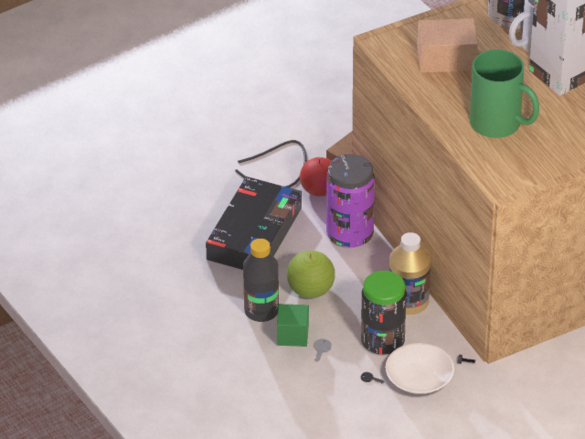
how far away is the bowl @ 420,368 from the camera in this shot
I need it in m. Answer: Roughly 4.24 metres.
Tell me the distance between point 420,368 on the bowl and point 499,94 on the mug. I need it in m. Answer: Roughly 0.46 metres.
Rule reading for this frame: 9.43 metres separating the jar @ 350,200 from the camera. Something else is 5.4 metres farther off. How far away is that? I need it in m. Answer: 14.83 metres.
